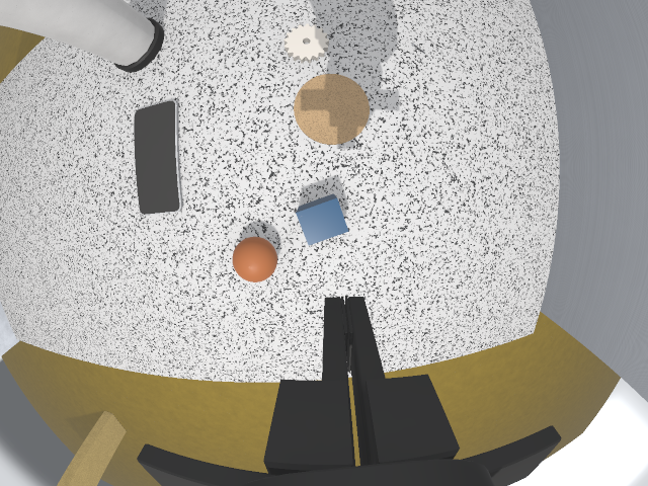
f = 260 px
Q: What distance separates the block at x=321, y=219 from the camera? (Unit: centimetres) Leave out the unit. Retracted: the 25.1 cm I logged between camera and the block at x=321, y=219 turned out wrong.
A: 28
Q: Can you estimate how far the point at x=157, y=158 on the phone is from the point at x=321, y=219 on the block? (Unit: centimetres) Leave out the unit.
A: 24
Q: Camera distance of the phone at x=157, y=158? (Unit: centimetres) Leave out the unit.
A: 29.3
